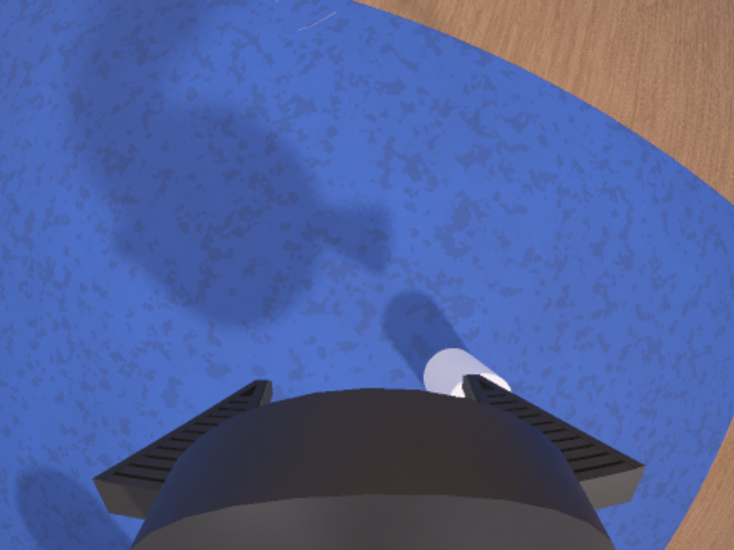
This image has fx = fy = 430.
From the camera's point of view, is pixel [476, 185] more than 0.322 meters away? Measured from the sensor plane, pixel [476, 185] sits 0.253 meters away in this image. No
